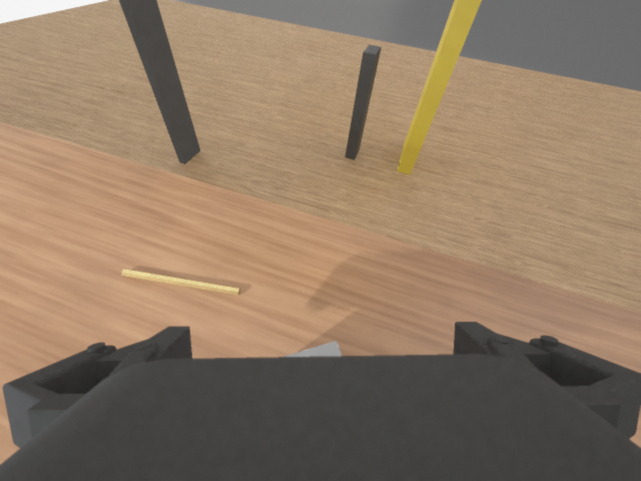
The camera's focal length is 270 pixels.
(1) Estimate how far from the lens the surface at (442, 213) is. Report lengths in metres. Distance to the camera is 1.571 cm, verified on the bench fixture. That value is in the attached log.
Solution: It looks closer to 1.571 m, so I'd double-check that 1.571 cm.
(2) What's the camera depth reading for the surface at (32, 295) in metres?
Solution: 0.156 m
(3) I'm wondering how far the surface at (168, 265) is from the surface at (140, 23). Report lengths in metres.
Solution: 1.505 m
